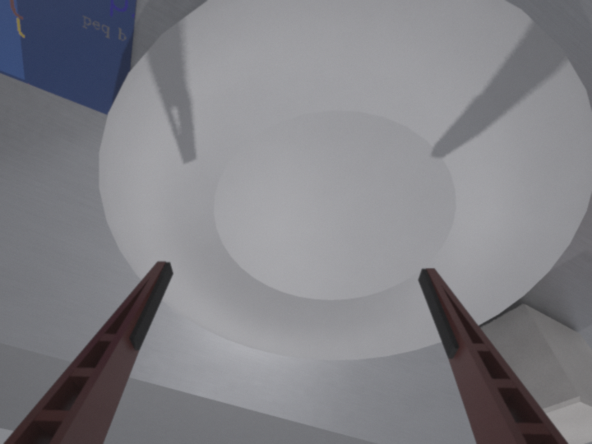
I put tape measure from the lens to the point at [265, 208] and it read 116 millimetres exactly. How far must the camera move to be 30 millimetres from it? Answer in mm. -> 86 millimetres
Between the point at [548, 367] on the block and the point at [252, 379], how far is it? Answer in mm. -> 156 millimetres
